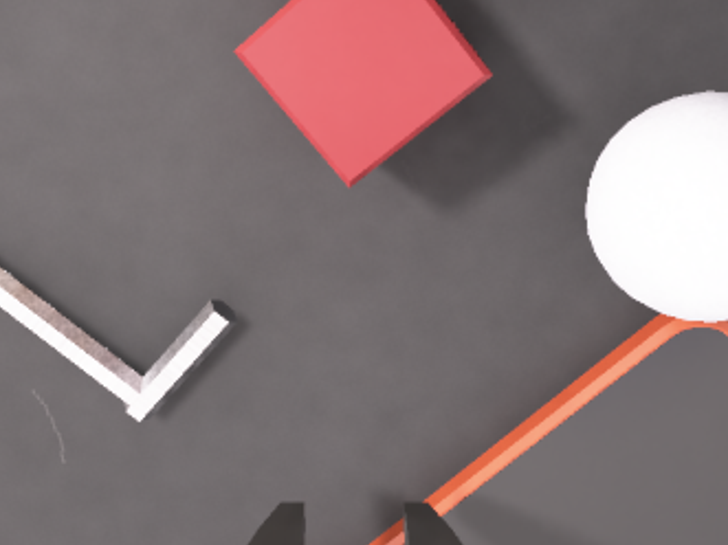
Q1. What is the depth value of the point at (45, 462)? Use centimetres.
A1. 20.7

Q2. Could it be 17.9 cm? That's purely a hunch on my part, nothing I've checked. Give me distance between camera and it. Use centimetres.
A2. 20.7

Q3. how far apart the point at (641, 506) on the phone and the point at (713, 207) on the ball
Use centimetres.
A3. 8.1

